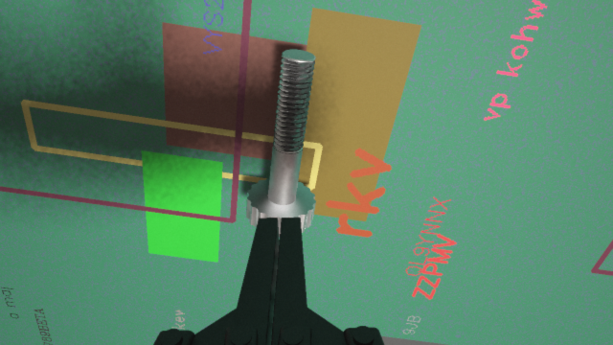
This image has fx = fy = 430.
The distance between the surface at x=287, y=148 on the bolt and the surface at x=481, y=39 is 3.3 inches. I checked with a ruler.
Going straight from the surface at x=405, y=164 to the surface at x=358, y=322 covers 4.3 inches.
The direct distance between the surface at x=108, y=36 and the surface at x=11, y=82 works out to 2 inches.
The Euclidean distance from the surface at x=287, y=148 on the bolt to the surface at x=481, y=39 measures 3.3 inches.
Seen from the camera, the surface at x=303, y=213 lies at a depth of 7 inches.
